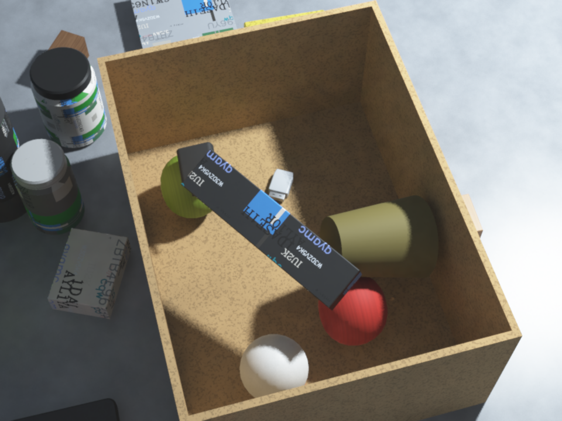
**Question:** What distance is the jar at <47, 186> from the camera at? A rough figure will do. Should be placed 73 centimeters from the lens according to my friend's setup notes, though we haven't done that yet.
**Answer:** 98 centimeters

